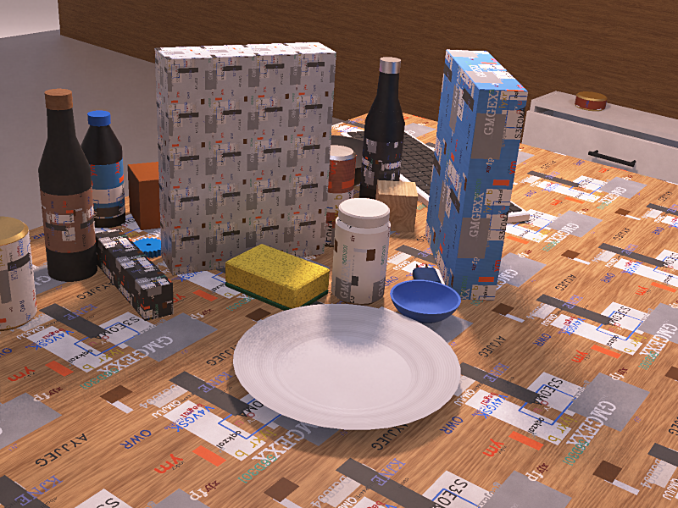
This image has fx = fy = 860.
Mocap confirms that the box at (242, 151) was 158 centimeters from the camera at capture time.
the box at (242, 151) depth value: 158 centimeters
